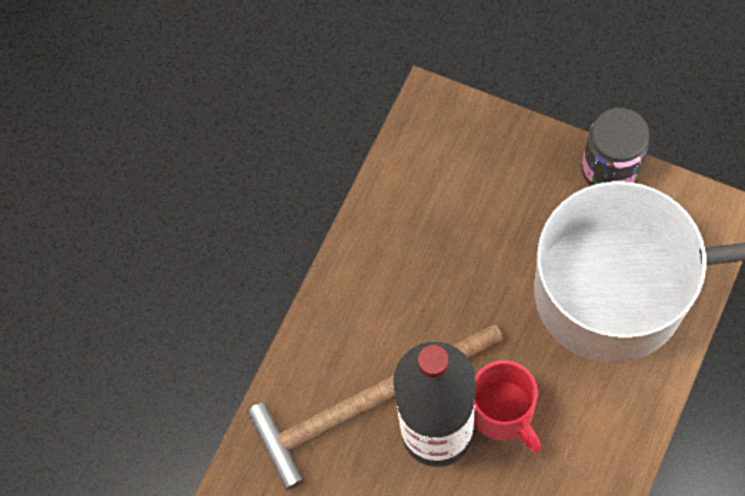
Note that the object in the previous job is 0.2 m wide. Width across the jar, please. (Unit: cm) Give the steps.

Distance ≈ 154.0 cm
Endpoints: (585, 147), (647, 147)
Size in pixels = 647 − 585 = 62 px
Focal length ≈ 1230 px
Actual size = distance × size in pixels ÷ focal length = 154.0 × 62 ÷ 1230 = 7.8 cm
